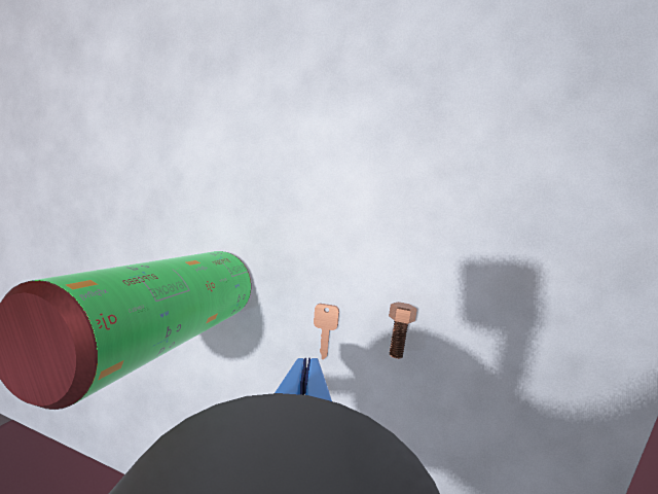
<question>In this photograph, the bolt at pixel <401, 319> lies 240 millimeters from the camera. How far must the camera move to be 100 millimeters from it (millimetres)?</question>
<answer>140 millimeters.</answer>
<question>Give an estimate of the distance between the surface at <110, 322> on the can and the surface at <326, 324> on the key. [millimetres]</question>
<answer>Approximately 163 millimeters.</answer>
